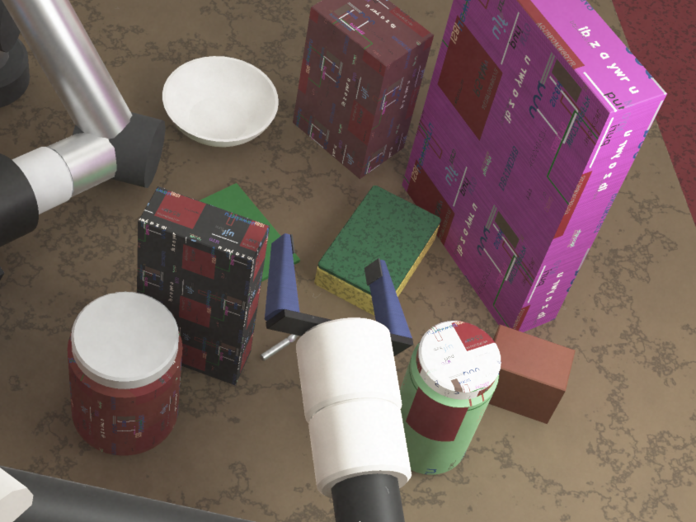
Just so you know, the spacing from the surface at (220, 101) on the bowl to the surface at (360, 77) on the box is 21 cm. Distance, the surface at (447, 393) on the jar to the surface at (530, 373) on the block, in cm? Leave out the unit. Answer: 15.2
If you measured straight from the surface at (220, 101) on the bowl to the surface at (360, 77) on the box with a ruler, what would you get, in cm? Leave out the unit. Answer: 21
